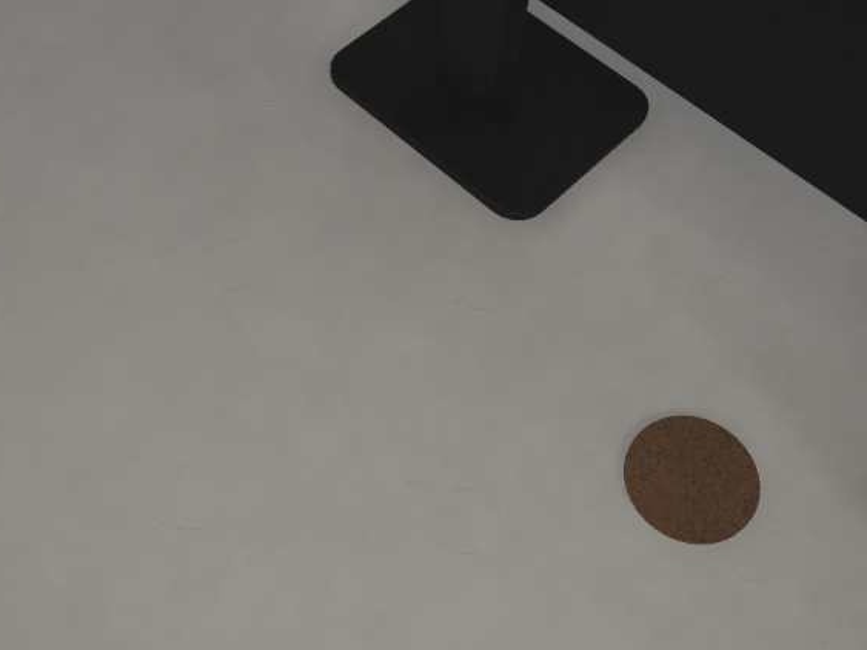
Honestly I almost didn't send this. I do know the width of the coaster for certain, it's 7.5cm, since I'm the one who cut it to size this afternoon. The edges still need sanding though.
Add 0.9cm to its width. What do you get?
Going by the figure you gave, it's 8.4cm.
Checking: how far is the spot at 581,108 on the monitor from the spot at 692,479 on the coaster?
Straight line: 27.3cm.
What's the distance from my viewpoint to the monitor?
64.7cm.
